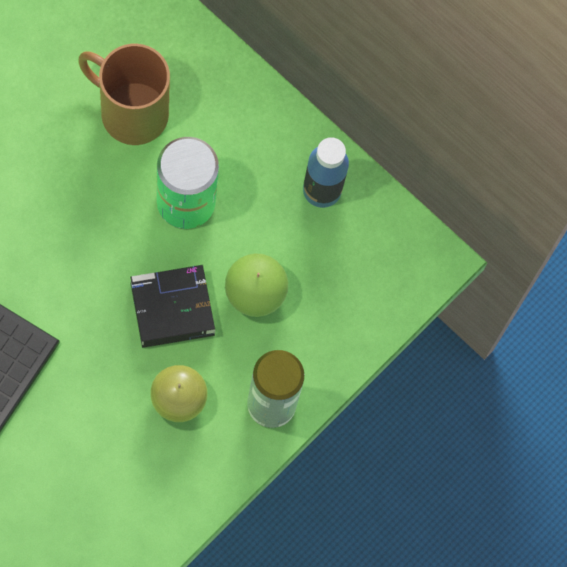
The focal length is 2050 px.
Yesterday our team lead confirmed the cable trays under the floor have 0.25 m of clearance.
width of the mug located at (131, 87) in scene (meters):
0.09
